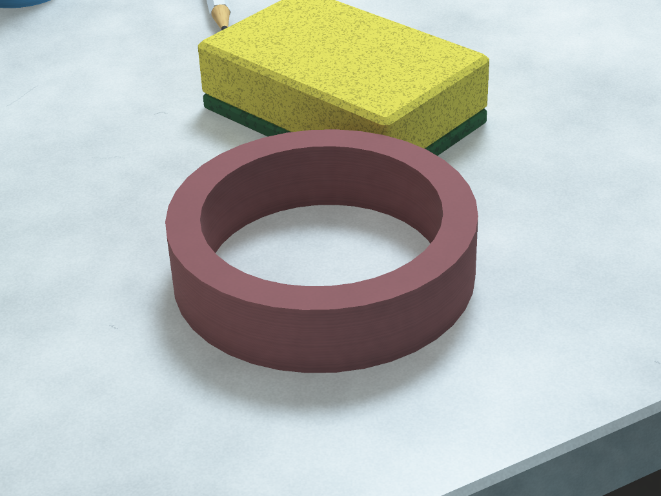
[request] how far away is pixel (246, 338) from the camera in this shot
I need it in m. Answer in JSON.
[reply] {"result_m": 0.379}
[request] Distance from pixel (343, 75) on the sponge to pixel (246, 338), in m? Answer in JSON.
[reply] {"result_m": 0.125}
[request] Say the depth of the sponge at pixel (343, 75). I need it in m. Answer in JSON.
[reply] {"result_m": 0.463}
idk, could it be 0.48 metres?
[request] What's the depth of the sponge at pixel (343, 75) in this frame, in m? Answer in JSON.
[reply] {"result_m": 0.463}
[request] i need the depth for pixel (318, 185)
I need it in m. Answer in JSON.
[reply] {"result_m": 0.445}
